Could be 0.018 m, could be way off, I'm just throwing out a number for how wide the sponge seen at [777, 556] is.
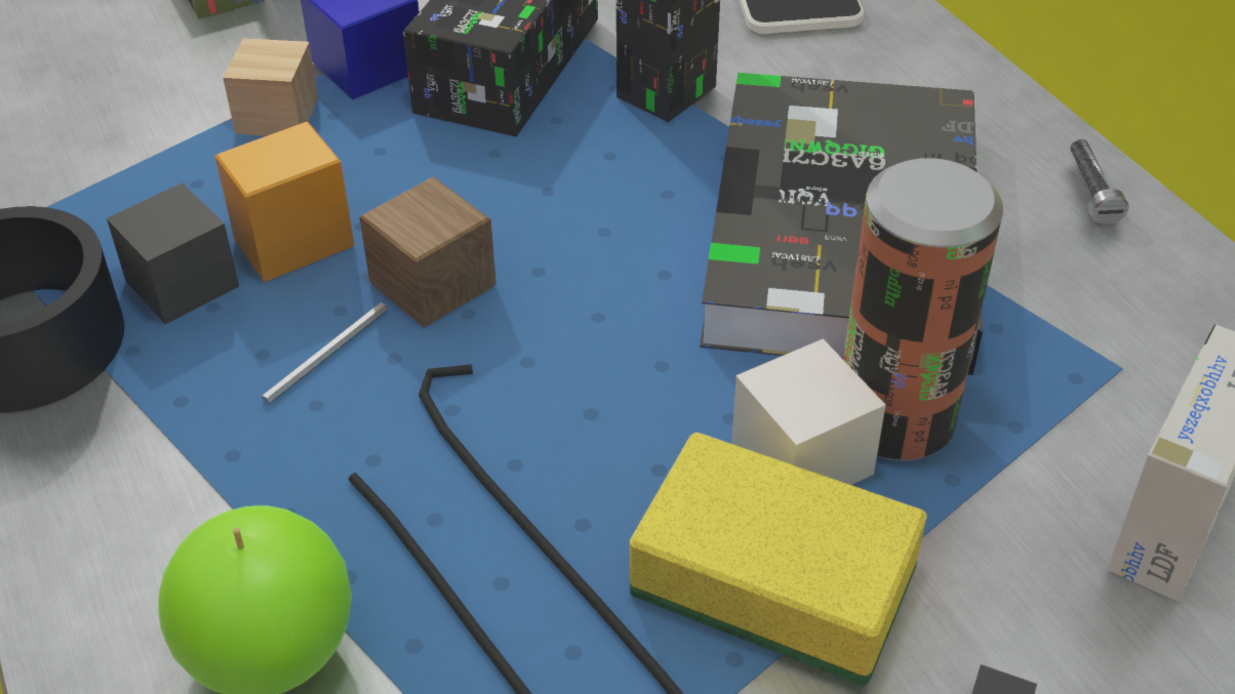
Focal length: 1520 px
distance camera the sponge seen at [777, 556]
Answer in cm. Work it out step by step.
Physical span: about 7.3 cm
Endpoints: (740, 638), (805, 470)
Span in the image = sqrt((805 - 740)^2 + (638 - 470)^2) = 180 px
Depth = focal length * physical span / span in the image = 1520 * 7.3 / 180 = 61.6 cm
